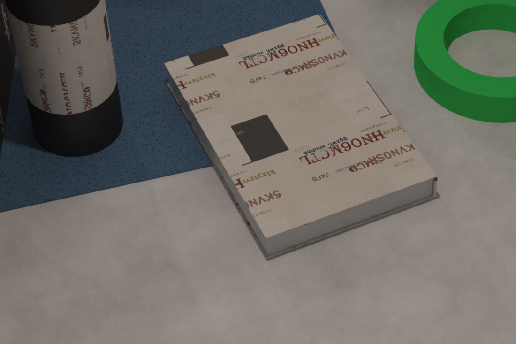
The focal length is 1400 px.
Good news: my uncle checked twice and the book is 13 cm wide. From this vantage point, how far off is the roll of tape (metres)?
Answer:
1.006 m.
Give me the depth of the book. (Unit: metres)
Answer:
0.981 m.
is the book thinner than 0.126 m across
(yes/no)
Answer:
No.
